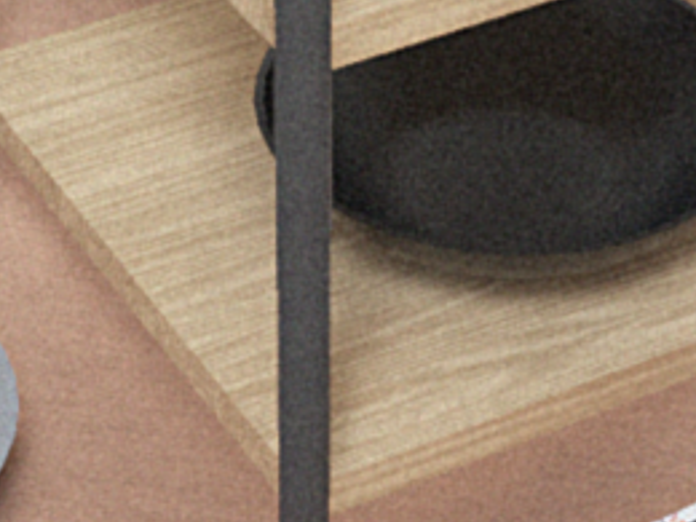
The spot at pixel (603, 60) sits 100 cm from the camera.
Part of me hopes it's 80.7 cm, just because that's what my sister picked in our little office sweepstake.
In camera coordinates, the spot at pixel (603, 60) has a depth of 100 cm.
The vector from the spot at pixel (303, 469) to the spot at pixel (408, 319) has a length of 9.1 cm.
